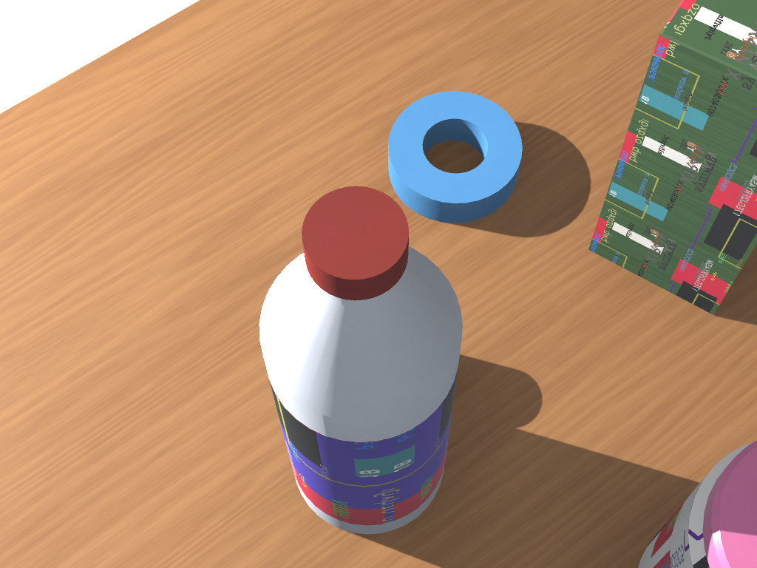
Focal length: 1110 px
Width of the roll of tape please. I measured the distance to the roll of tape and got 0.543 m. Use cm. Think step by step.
Distance = 54.3 cm (as stated)
Edges: (388, 157), (521, 157)
Apparent span = 521 - 388 = 133 px
Actual span = distance × apparent span / focal length = 54.3 × 133 / 1110 = 6.5 cm
